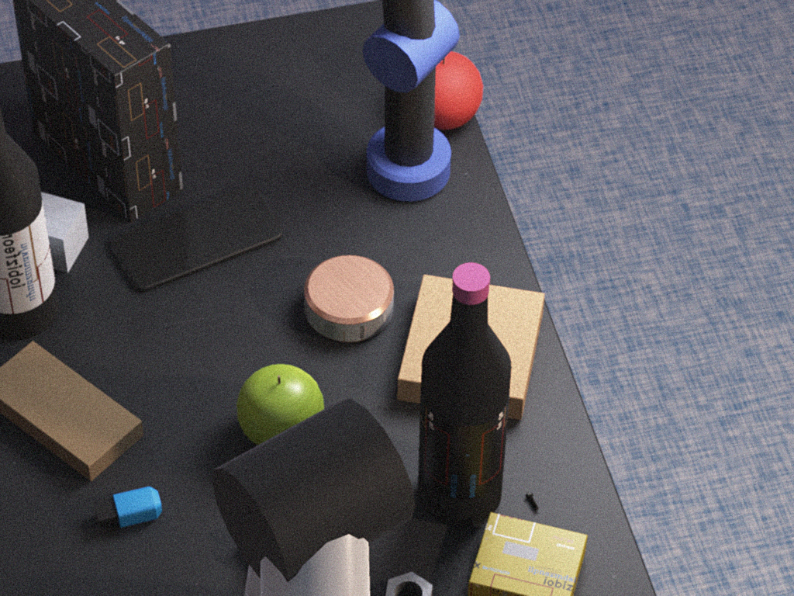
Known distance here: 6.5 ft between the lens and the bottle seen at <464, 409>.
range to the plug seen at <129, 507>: 6.9 ft.
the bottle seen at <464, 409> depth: 6.5 ft.
